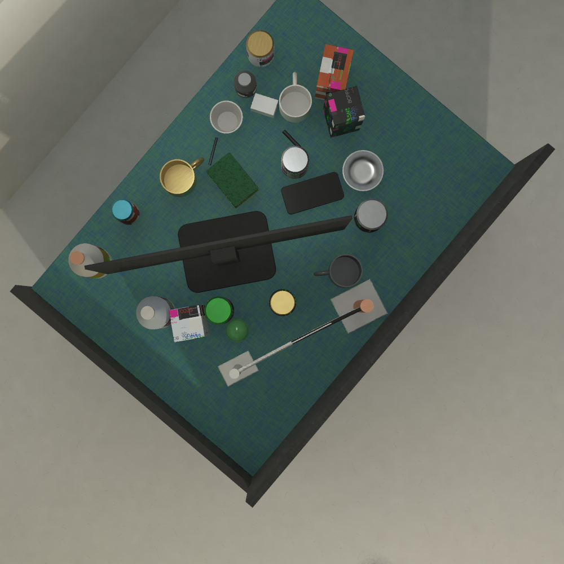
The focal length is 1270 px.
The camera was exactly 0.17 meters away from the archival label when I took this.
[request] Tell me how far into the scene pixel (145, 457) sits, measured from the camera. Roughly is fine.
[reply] It's 3.7 meters away.
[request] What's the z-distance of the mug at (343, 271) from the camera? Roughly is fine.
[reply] Roughly 3.1 meters from the viewpoint.
